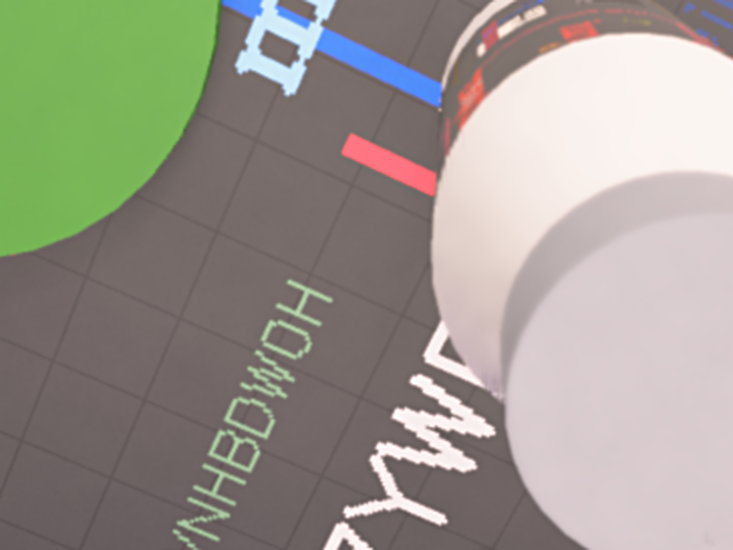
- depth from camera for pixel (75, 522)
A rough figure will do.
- 0.24 meters
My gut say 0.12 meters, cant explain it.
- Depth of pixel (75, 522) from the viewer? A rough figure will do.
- 0.24 meters
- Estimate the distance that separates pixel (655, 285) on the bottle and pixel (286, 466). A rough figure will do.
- 0.15 meters
